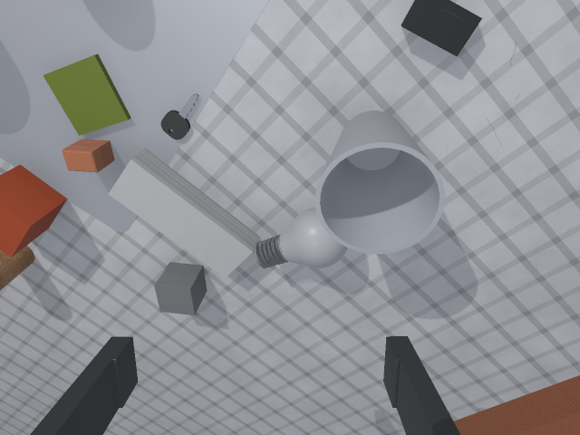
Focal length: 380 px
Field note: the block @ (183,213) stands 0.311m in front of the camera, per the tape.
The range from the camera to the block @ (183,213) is 0.311m.
